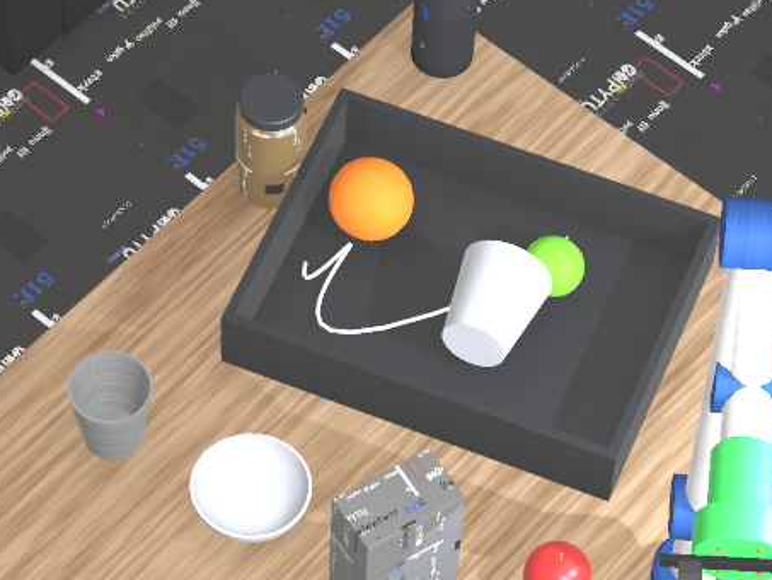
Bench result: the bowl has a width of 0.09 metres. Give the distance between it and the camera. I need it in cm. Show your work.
True size = 9.0 cm (from the question)
Edges: (211, 526), (291, 447)
Size in the image = √((291 - 211)² + (526 - 447)²) = 112 px
Focal length ≈ 3550 px
Depth = focal length × true size / size in the image = 3550 × 9.0 / 112 = 285.3 cm
